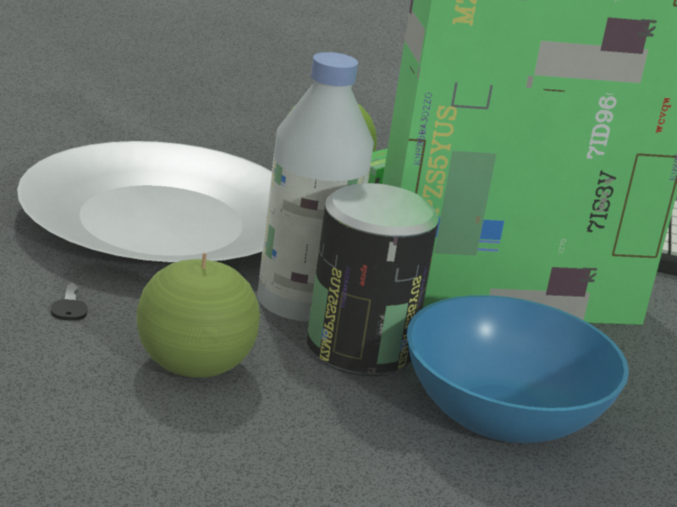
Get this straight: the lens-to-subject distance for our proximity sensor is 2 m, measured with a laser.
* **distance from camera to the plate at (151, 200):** 1.097 m
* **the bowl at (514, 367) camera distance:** 0.921 m
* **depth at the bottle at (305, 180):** 0.915 m
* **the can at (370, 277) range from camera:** 0.869 m
